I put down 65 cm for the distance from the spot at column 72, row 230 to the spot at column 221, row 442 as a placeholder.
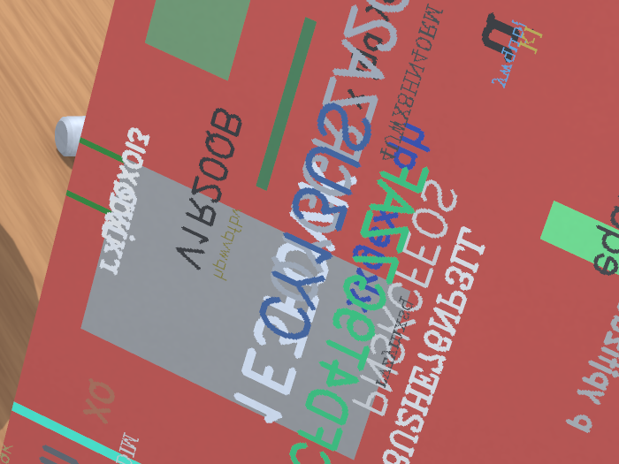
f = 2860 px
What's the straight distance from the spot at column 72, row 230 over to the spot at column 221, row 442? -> The direct distance between the spot at column 72, row 230 and the spot at column 221, row 442 works out to 2.7 cm.
